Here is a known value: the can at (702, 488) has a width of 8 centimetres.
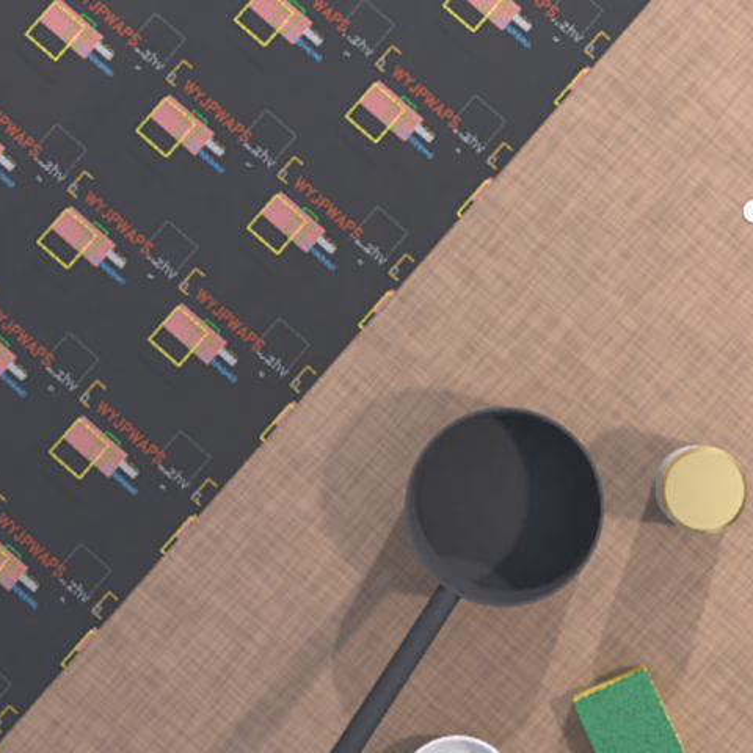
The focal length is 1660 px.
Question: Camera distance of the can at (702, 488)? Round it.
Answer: 146 centimetres from the camera.

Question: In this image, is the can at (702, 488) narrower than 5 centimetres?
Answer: No

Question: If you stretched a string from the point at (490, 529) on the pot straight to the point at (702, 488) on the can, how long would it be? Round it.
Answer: 23 centimetres

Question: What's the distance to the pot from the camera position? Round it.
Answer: The depth is 157 centimetres.

